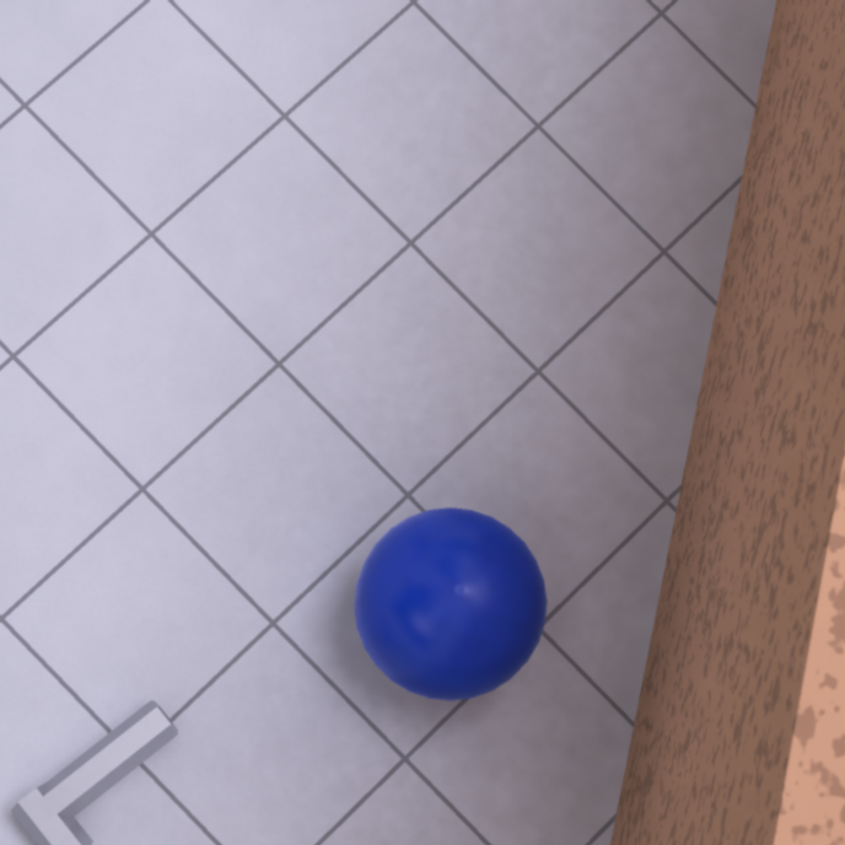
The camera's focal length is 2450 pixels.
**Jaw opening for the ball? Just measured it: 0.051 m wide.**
It's 0.051 m.

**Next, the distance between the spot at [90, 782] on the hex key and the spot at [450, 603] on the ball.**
0.112 m

